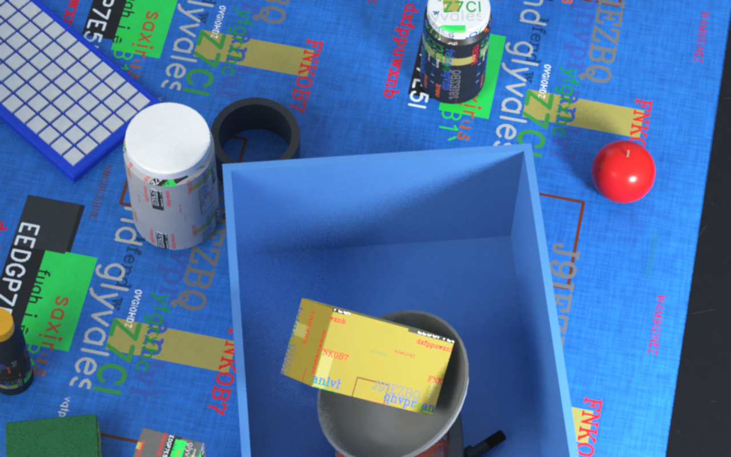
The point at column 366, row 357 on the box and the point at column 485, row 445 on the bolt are 0.22 m apart.
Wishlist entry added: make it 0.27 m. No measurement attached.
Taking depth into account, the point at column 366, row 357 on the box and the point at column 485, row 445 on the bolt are 0.22 m apart.
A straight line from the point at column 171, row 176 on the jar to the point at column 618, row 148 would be 0.47 m long.
